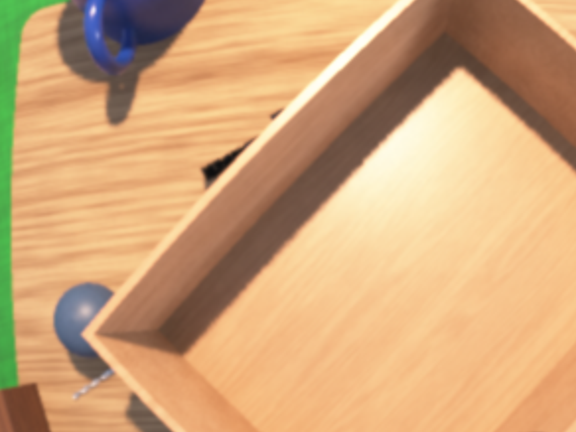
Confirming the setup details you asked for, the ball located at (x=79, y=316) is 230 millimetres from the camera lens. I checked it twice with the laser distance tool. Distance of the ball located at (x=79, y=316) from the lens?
230 millimetres.

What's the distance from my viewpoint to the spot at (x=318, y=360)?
243 millimetres.

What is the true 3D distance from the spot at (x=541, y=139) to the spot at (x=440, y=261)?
70 millimetres.

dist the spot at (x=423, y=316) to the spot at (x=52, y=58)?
218 millimetres.

